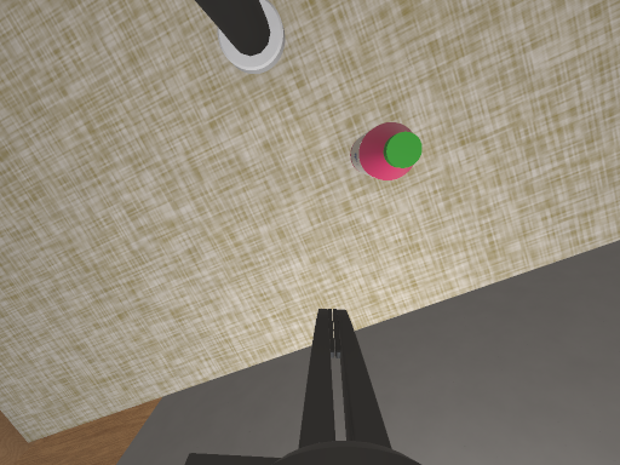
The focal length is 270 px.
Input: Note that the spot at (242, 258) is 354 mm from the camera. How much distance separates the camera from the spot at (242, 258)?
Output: 354 mm
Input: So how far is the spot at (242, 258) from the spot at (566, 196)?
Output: about 388 mm
